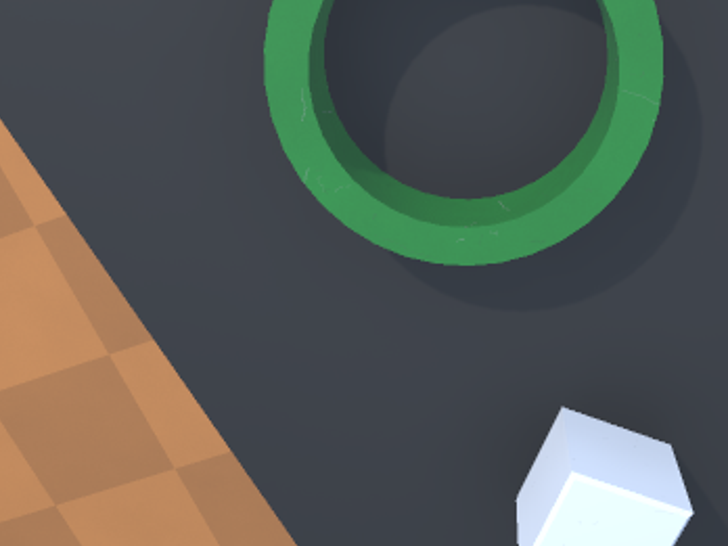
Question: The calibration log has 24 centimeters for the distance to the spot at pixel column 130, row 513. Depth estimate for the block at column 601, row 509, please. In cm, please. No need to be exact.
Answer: 19

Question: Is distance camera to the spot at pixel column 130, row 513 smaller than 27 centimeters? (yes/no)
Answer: yes

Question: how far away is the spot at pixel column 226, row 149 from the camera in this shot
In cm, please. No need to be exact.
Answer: 20

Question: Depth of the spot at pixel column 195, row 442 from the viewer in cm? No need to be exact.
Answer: 23

